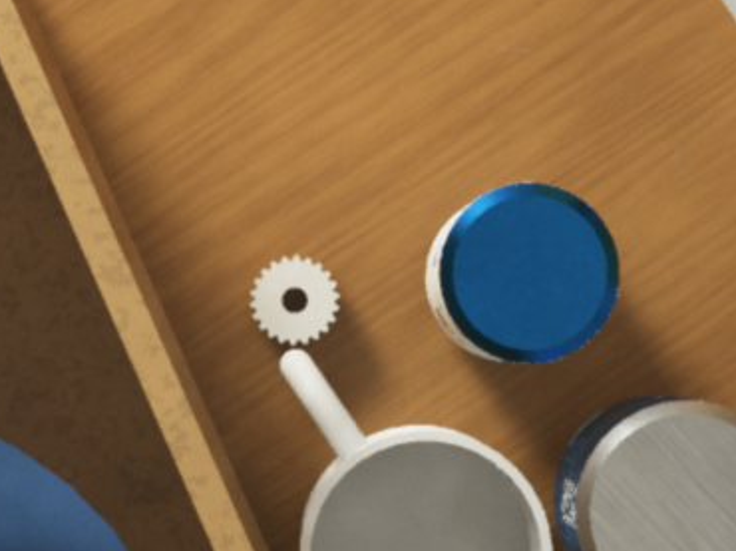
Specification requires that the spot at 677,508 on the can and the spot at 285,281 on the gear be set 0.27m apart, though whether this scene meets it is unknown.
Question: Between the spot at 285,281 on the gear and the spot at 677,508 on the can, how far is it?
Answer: 0.17m

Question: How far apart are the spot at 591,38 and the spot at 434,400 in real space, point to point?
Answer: 0.13m

